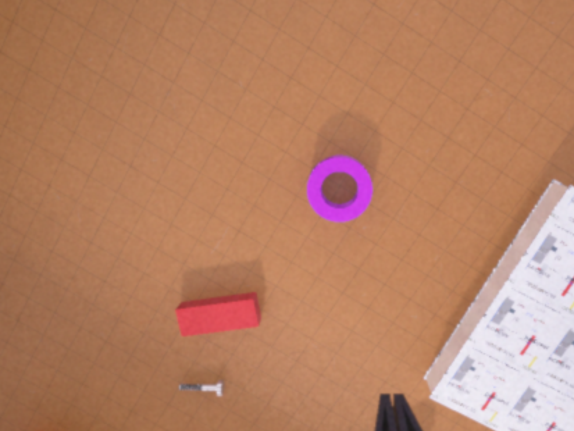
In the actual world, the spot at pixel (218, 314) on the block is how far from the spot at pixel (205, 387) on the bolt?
Approximately 8.3 centimetres.
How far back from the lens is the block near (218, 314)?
That's 43.5 centimetres.
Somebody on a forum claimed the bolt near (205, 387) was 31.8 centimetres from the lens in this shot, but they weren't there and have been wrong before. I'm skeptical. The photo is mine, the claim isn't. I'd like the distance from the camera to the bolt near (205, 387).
It's 46.3 centimetres away.
